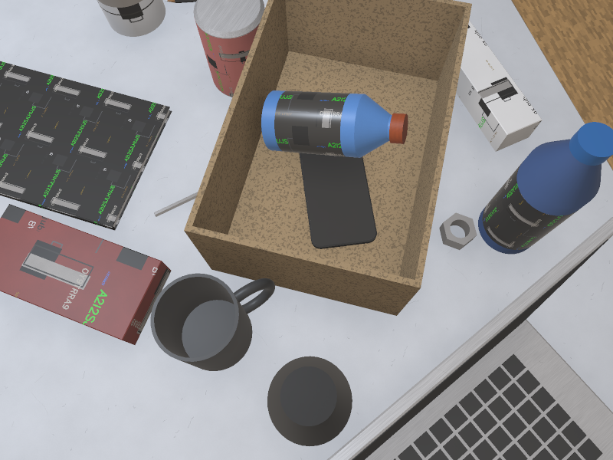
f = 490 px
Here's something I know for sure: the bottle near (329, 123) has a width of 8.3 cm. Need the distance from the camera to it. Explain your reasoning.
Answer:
Actual size ≈ 8.3 cm (given)
Opposite edges: (333, 154), (336, 92)
Apparent size = √((336 - 333)² + (154 - 92)²) = 62 px
Depth = focal length · actual size / apparent size = 490 · 8.3 / 62 = 65.6 cm
